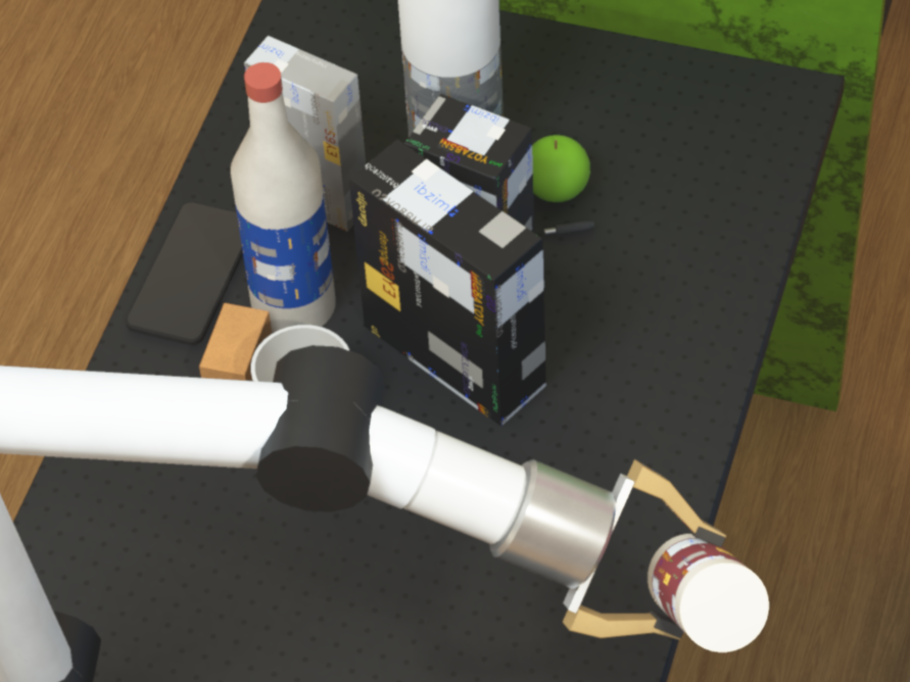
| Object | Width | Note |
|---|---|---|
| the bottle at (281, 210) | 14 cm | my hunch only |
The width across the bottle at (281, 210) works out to 7 cm.
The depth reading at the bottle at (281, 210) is 241 cm.
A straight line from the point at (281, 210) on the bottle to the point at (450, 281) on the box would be 16 cm long.
